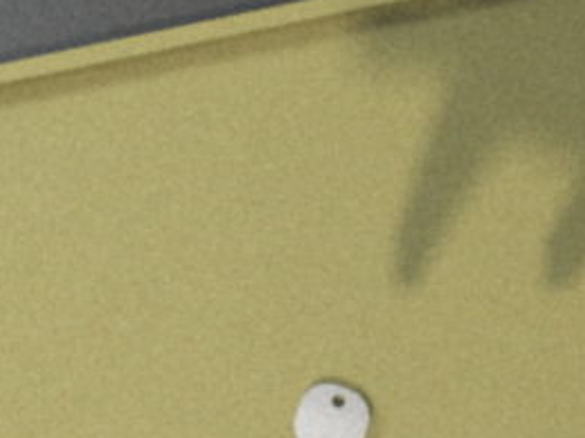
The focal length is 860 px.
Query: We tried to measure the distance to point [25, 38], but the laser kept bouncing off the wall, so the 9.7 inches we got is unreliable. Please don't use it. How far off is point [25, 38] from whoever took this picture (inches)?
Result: 10.7 inches
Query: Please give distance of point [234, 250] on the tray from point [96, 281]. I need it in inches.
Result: 1.7 inches
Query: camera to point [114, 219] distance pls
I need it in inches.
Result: 10.3 inches
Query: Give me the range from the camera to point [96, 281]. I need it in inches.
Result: 10.3 inches
